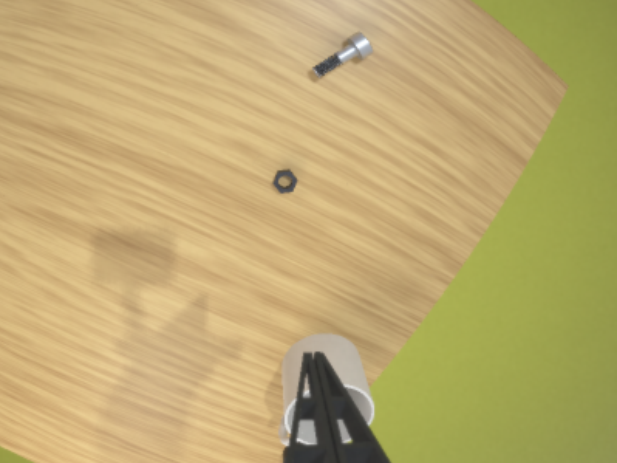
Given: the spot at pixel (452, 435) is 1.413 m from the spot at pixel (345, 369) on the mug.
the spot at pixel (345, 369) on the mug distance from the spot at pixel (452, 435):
1.413 m.
